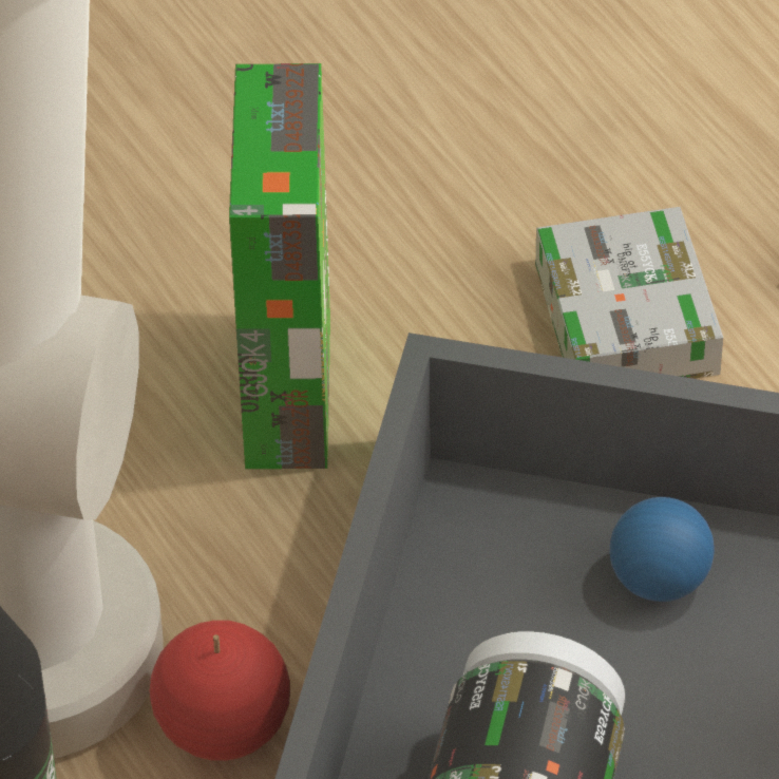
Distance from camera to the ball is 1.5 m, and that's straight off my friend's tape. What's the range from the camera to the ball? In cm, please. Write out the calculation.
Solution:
Depth ≈ 150.0 cm (as stated)
So the depth is 150.0 cm.
